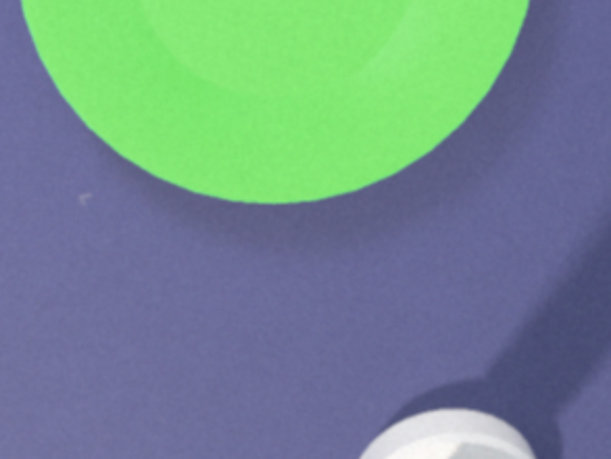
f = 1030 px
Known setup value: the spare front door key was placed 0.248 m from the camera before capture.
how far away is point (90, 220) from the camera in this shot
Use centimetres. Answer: 42.6 cm
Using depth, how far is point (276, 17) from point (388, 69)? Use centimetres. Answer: 4.8 cm
